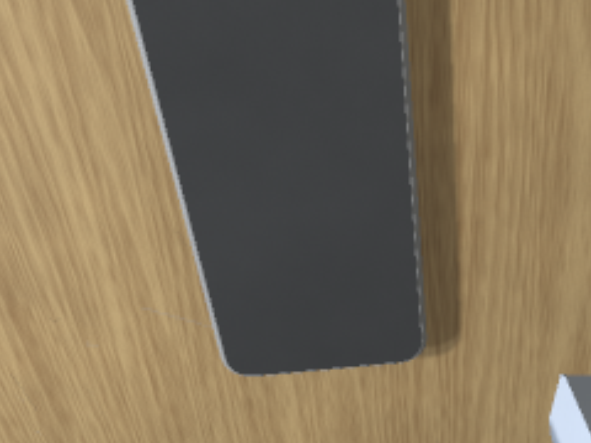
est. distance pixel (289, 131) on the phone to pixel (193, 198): 3.5 cm
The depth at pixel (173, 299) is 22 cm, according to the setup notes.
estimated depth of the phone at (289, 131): 18.1 cm
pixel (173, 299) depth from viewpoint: 22 cm
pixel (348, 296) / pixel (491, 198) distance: 5 cm
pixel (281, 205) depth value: 19.3 cm
